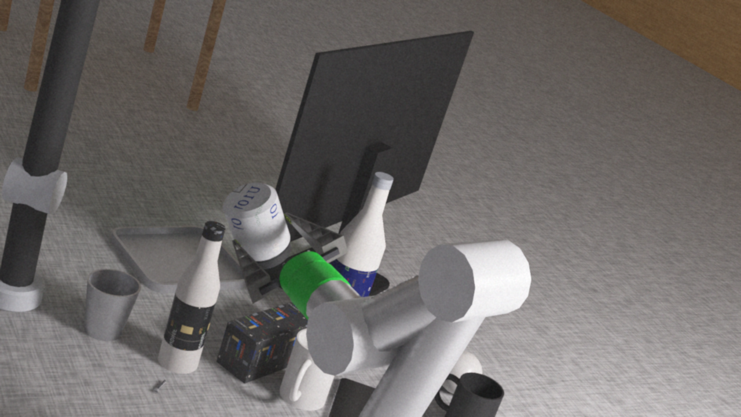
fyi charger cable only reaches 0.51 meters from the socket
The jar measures 0.07 meters across.
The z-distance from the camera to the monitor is 1.86 meters.
